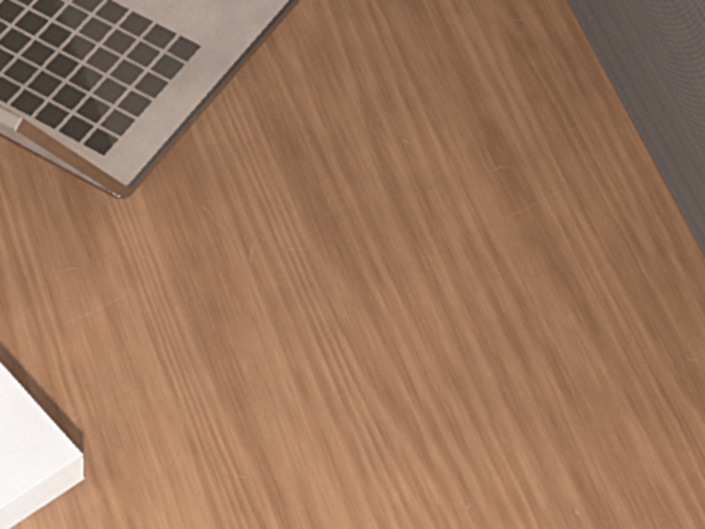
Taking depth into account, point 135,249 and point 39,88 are 0.13 meters apart.
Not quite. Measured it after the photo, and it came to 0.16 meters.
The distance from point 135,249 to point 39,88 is 0.16 meters.
